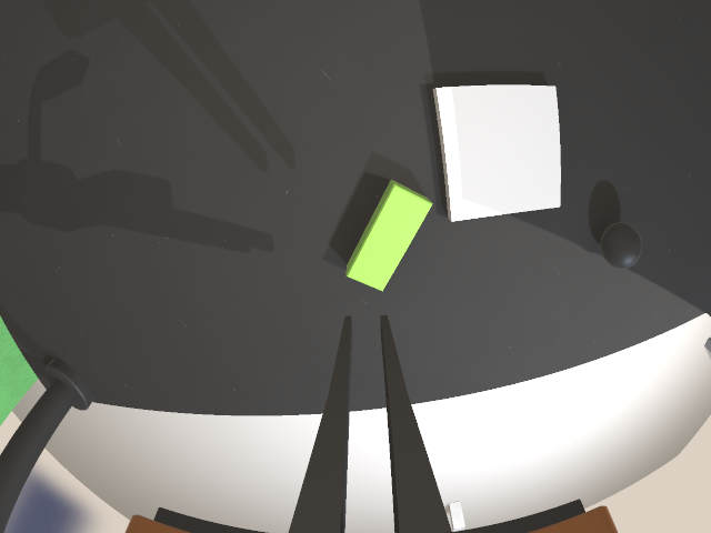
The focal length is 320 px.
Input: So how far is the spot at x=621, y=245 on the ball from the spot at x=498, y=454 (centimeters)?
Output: 190.9 centimeters.
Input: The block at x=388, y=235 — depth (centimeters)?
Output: 20.1 centimeters.
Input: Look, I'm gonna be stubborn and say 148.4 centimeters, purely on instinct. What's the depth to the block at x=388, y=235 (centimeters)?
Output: 20.1 centimeters.
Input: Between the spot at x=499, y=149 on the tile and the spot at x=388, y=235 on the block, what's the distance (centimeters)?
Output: 9.6 centimeters.
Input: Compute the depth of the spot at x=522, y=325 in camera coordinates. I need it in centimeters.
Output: 25.7 centimeters.
